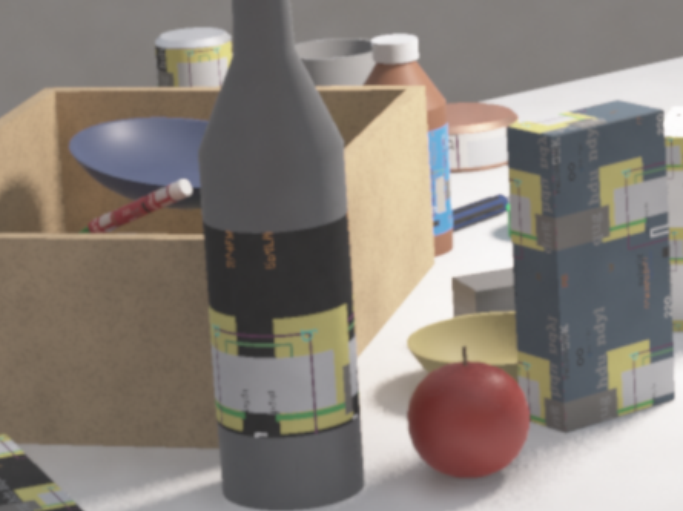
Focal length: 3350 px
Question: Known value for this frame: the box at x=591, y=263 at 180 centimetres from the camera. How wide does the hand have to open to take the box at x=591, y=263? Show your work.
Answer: Distance from the camera = 180.0 cm, as given
Edge pixels: (512, 270), (669, 262)
Size in pixels = √((669 − 512)² + (270 − 262)²) = 157 px
Physical size = distance from the camera × size in pixels ÷ focal length = 180.0 × 157 ÷ 3350 = 8.4 cm
